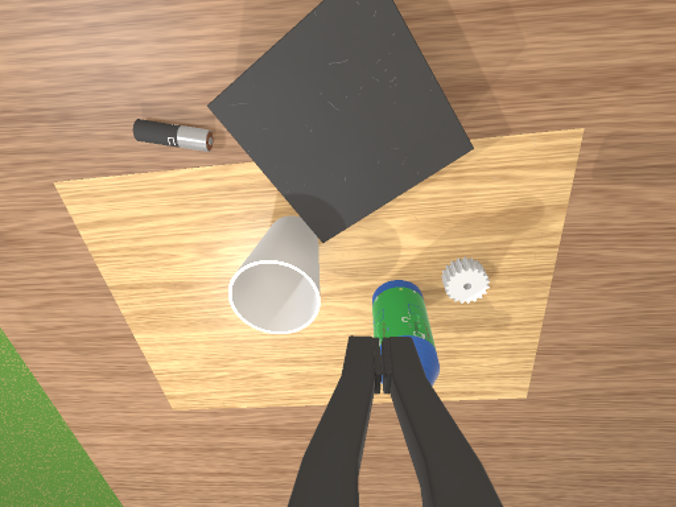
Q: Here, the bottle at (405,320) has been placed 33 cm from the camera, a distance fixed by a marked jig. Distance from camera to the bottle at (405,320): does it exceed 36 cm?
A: No.
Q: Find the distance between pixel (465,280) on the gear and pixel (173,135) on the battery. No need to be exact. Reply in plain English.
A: As the crow flies, pixel (465,280) on the gear to pixel (173,135) on the battery is 29 cm.
